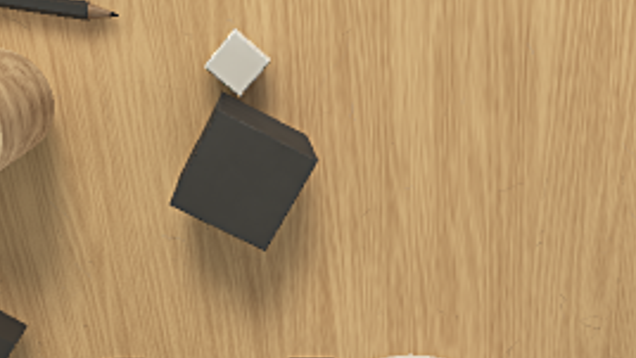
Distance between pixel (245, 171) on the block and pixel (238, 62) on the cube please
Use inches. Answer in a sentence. The Euclidean distance from pixel (245, 171) on the block to pixel (238, 62) on the cube measures 1.9 inches.
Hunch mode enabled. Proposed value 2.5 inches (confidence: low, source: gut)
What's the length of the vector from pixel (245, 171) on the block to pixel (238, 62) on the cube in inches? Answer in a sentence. From pixel (245, 171) on the block to pixel (238, 62) on the cube it is 1.9 inches.
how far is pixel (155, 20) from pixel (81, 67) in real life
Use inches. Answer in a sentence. In the real scene, pixel (81, 67) and pixel (155, 20) are separated by 1.7 inches, point to point.
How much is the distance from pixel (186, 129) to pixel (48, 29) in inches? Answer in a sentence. Going straight from pixel (186, 129) to pixel (48, 29) covers 3.1 inches.
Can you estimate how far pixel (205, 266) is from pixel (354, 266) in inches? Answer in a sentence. The direct distance between pixel (354, 266) and pixel (205, 266) works out to 3.1 inches.
